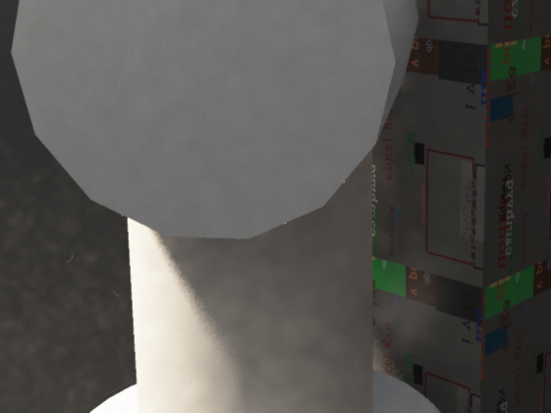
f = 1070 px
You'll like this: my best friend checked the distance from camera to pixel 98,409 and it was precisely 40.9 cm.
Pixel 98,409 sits 40.9 cm from the camera.
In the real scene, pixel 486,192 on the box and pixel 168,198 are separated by 13.7 cm, point to point.
